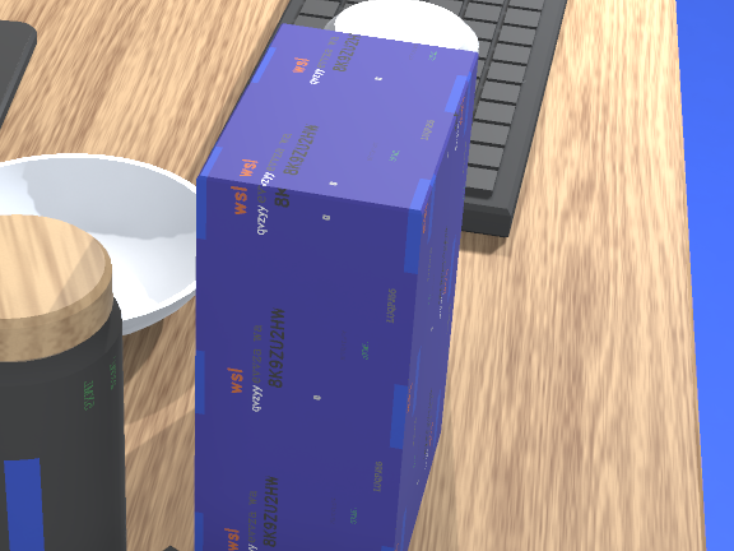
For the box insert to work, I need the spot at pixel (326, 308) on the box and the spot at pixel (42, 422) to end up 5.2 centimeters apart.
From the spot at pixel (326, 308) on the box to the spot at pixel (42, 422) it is 8.7 centimeters.
